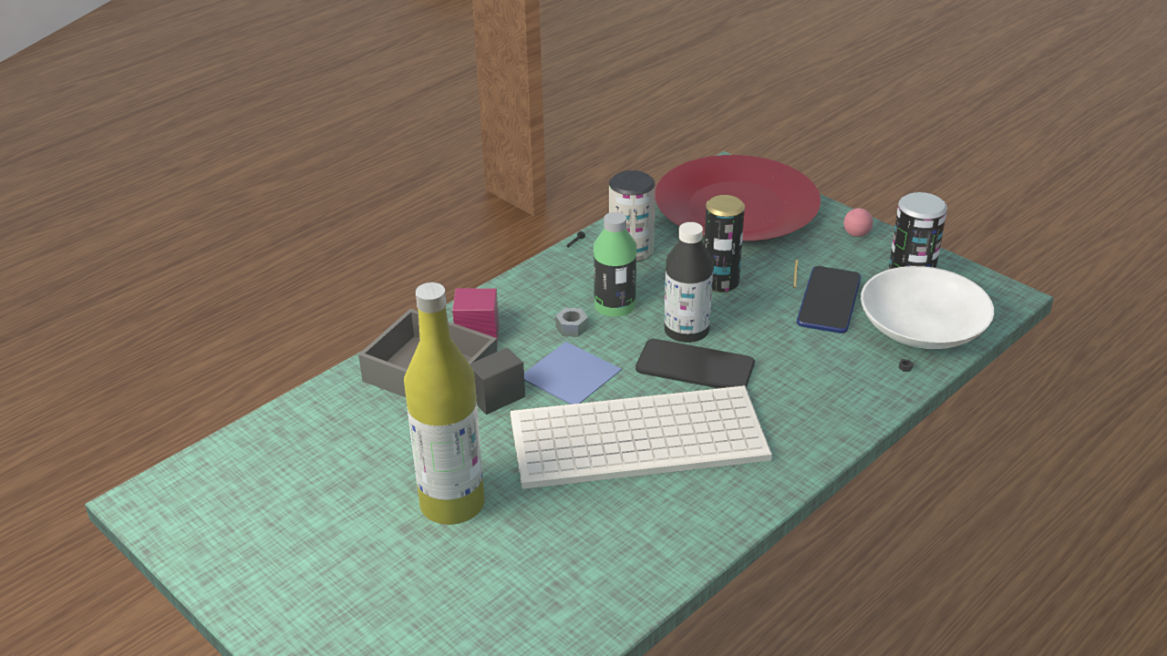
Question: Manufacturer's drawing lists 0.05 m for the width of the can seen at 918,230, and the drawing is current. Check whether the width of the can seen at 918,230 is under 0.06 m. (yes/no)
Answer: Yes.

